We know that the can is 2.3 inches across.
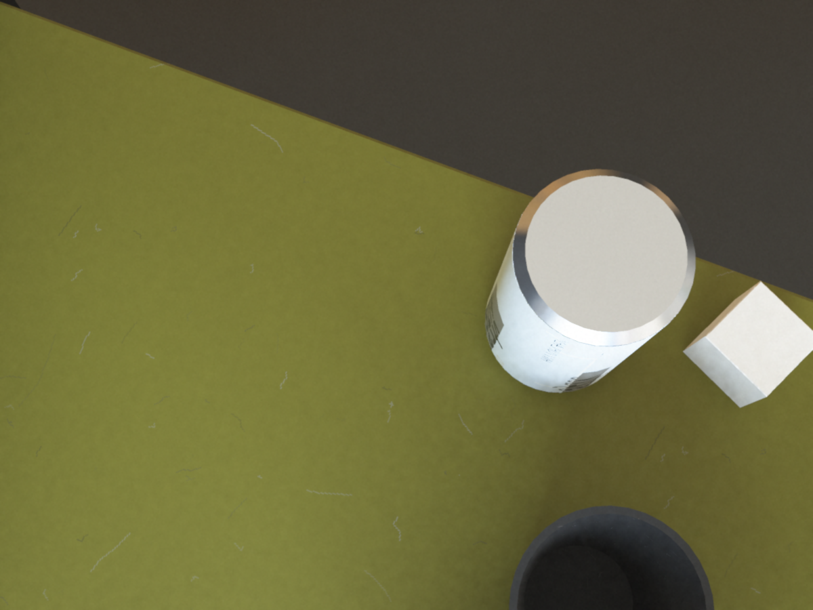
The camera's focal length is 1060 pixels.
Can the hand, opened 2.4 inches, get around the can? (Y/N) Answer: Y
